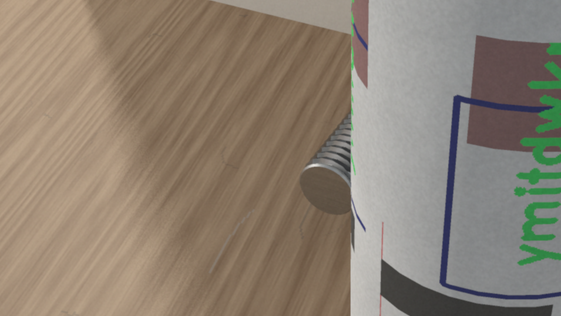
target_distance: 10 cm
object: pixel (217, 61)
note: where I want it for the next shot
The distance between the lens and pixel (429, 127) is 15 cm.
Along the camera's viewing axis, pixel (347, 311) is 25 cm out.
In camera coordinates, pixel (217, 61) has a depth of 34 cm.
